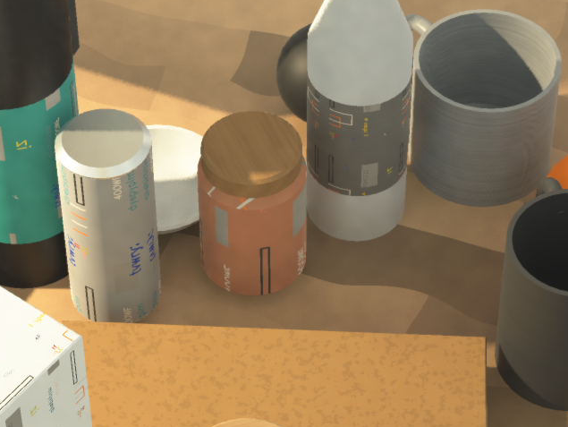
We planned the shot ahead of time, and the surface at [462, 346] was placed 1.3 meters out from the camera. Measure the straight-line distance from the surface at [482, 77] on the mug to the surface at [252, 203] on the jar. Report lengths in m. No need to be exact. about 0.2 meters
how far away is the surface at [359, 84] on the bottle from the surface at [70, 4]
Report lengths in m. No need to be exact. about 0.2 meters
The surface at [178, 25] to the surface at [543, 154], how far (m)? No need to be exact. about 0.3 meters
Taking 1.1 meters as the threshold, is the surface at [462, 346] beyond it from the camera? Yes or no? yes
